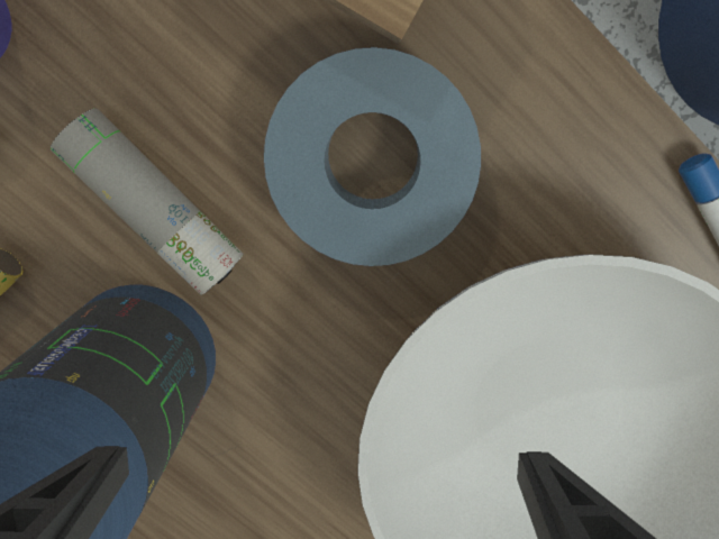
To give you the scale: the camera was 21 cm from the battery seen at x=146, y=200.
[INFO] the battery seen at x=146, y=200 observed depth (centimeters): 21
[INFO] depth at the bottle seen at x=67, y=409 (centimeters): 15.8
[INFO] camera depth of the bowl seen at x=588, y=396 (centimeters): 24
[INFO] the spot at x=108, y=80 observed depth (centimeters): 21.8
